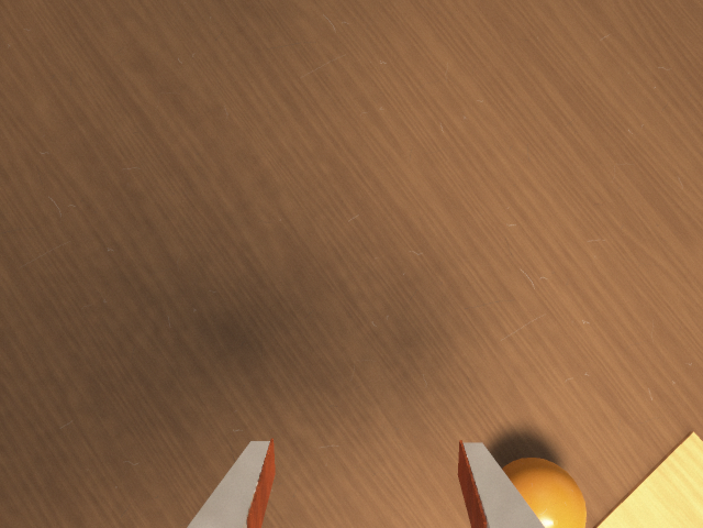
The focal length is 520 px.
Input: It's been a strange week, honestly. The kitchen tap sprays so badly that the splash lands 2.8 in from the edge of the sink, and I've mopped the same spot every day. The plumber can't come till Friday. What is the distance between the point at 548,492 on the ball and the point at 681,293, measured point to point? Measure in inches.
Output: ~5 in
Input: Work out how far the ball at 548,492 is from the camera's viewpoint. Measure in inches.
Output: ~8.4 in
